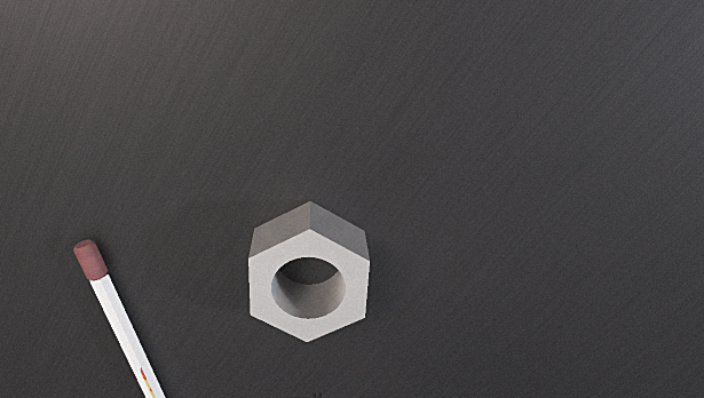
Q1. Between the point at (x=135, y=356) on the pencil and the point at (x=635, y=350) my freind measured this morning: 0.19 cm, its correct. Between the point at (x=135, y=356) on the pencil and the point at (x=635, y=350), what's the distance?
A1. Roughly 0.19 m. The 0.19 cm figure must have the wrong number or unit.

